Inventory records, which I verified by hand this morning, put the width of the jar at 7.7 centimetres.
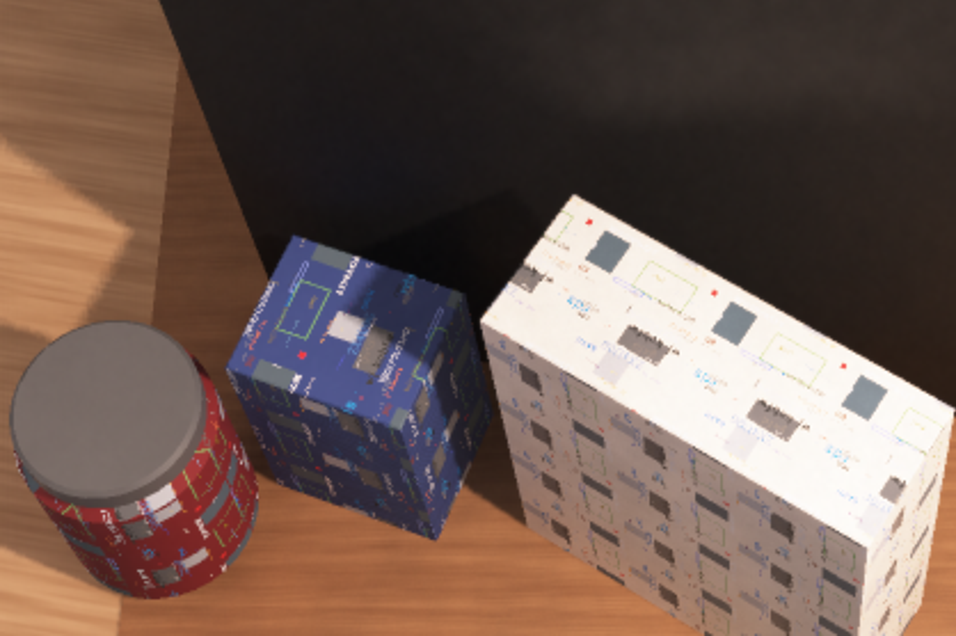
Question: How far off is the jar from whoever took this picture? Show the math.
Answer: Actual size = 7.7 cm (from the question)
Opposite edges: (42, 505), (226, 413)
Apparent size = √((226 - 42)² + (505 - 413)²) = 206 px
Focal length ≈ 2530 px
Depth = focal length · actual size / apparent size = 2530 · 7.7 / 206 = 94.6 cm
